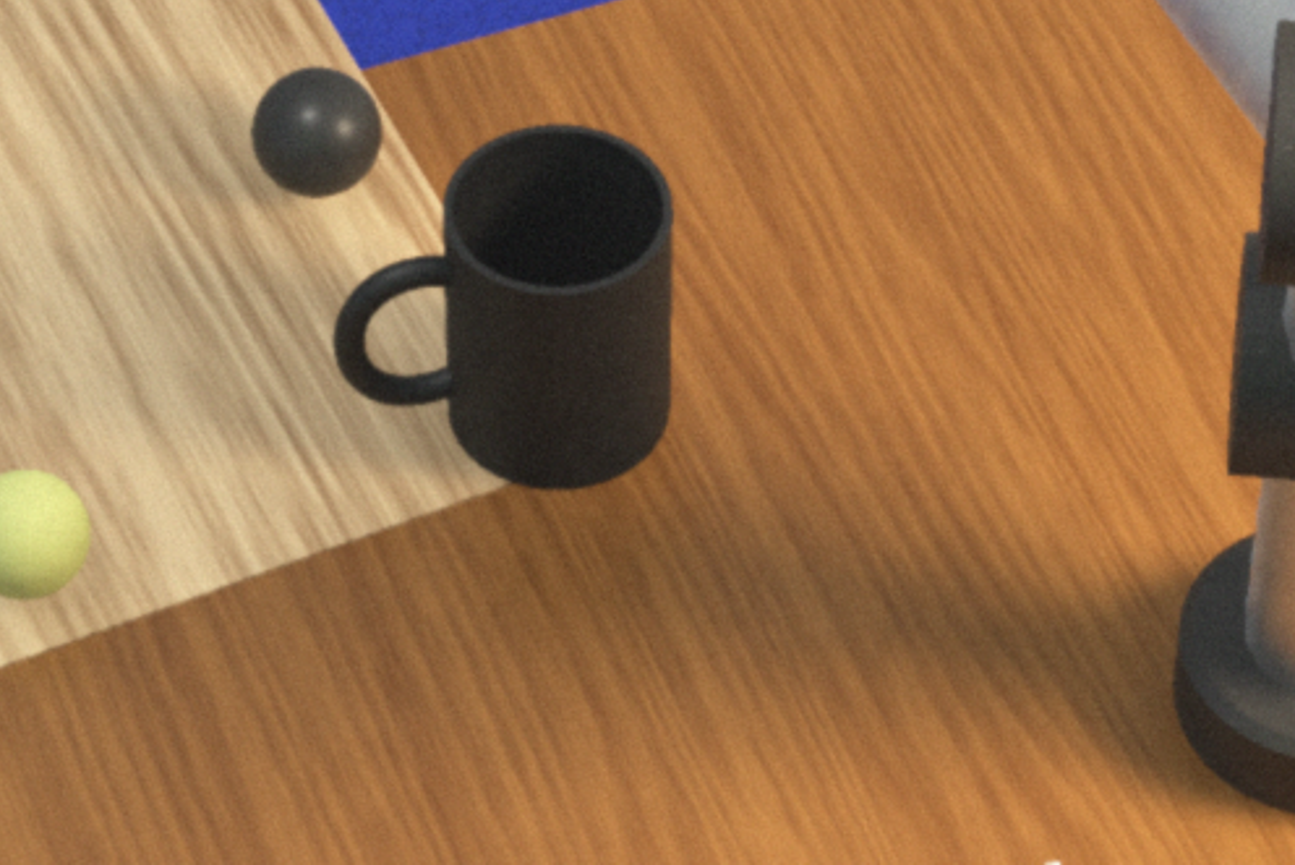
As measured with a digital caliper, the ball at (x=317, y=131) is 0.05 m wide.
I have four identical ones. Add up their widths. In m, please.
0.2 m.
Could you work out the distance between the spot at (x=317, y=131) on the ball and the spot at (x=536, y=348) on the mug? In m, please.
0.17 m.
